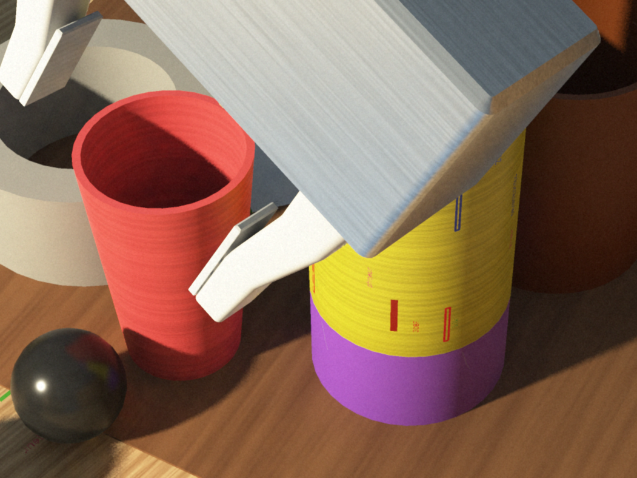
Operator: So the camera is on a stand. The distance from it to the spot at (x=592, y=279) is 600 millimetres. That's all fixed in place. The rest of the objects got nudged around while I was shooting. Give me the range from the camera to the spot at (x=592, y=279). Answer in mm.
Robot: 600 millimetres
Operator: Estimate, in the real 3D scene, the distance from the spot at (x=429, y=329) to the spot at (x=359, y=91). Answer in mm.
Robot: about 232 millimetres
